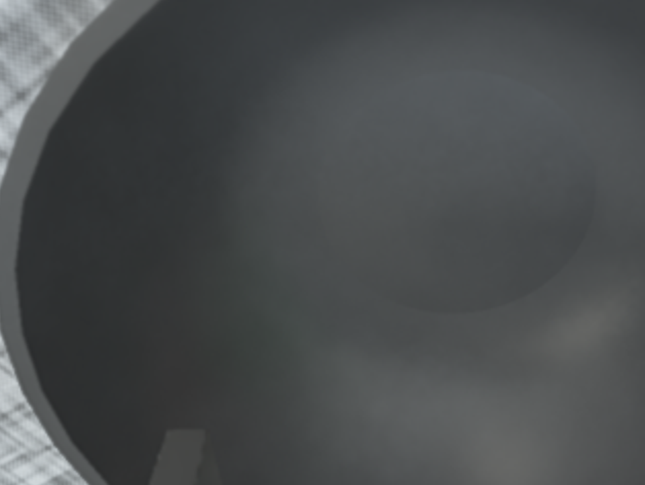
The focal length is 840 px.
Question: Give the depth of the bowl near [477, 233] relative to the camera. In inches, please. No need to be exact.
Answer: 6 inches.

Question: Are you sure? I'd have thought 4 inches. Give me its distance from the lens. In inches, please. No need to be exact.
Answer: 6 inches.

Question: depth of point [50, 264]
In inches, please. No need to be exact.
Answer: 5 inches.

